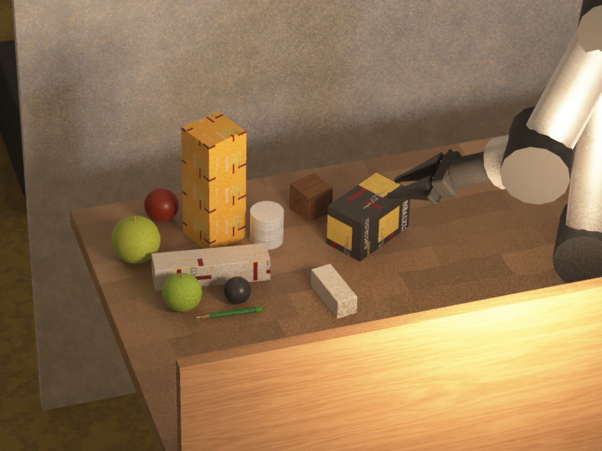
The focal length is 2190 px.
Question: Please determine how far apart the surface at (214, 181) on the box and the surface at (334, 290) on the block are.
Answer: approximately 0.26 metres

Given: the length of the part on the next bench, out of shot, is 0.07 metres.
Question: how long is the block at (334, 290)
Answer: approximately 0.1 metres

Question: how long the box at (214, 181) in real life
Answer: approximately 0.22 metres

